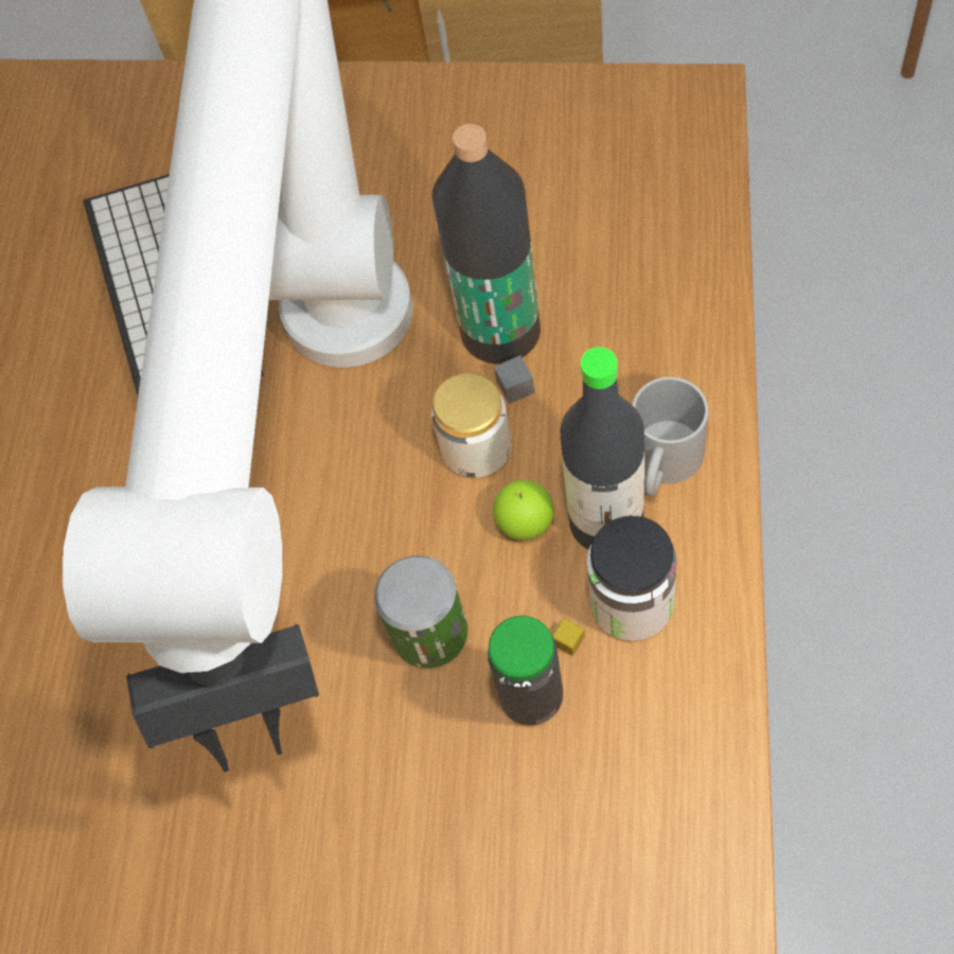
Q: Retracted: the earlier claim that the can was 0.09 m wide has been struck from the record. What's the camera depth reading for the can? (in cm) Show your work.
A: Real size ≈ 7.0 cm
Edge pixels: (384, 624), (459, 599)
Apparent size = √((459 − 384)² + (624 − 599)²) = 79 px
Focal length ≈ 1360 px
Depth = focal length × real size ÷ apparent size = 1360 × 7.0 ÷ 79 = 120.5 cm
